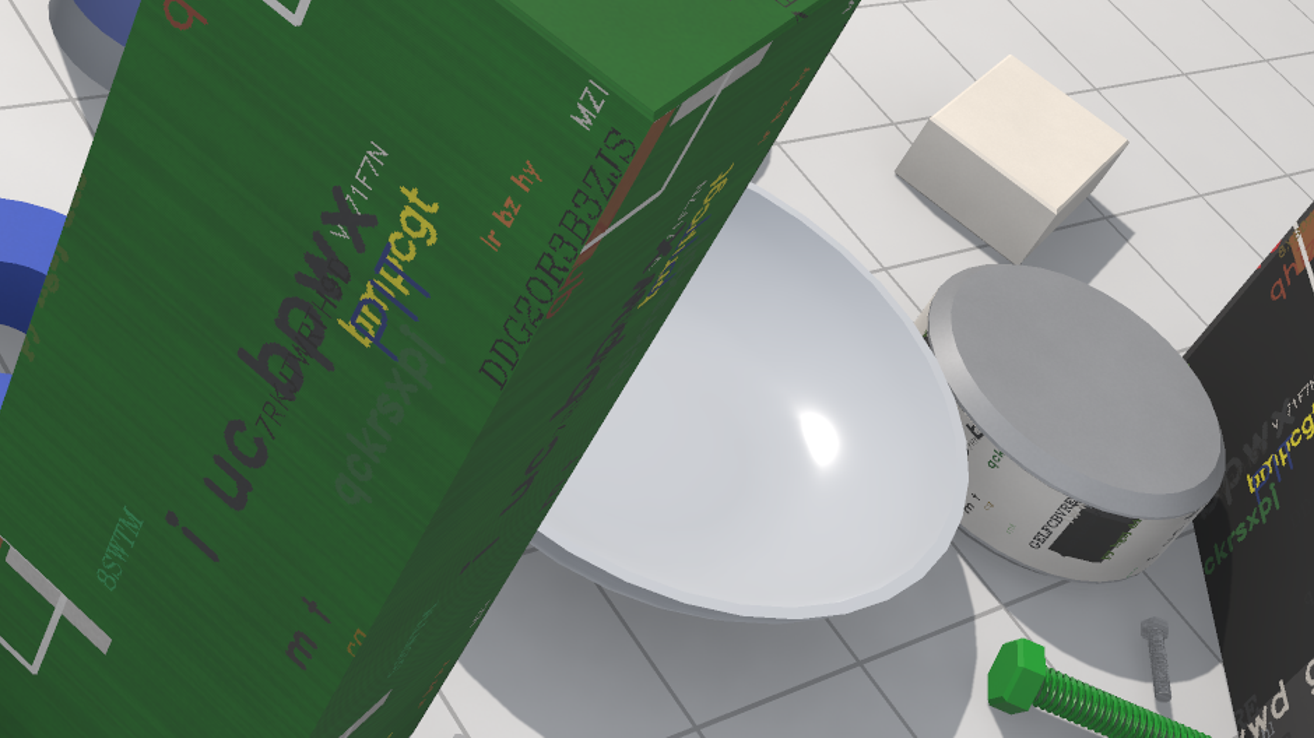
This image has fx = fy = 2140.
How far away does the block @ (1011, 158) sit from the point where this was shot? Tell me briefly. 63.2 centimeters from the camera.
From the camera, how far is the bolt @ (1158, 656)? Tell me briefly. Estimated at 52.5 centimeters.
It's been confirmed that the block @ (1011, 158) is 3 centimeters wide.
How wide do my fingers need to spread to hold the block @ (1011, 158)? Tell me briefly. According to the information above, 3 centimeters.
